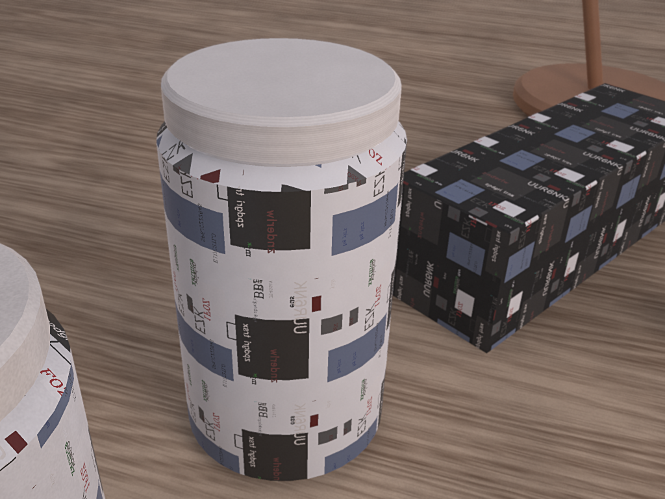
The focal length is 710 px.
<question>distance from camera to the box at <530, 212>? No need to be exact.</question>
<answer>Depth: 31 cm.</answer>
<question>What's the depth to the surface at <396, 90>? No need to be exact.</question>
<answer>Somewhere near 21 cm.</answer>
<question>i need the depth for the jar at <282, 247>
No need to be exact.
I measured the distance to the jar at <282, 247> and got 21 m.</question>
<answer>I think there's been a mix-up: it looks like 21 cm, not 21 m.</answer>
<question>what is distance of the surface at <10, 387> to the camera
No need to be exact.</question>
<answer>The surface at <10, 387> sits about 14 cm away.</answer>
